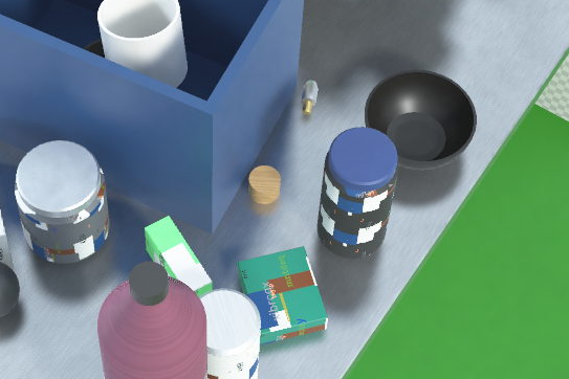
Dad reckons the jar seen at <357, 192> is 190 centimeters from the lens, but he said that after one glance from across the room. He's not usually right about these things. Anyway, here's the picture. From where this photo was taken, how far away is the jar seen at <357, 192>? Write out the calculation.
Actual span ≈ 6.7 cm
Opposite edges: (322, 187), (392, 197)
Span in pixels = √((392 − 322)² + (197 − 187)²) = 71 px
Focal length ≈ 1500 px
Distance = focal length × actual span / span in pixels = 1500 × 6.7 / 71 = 141.5 cm
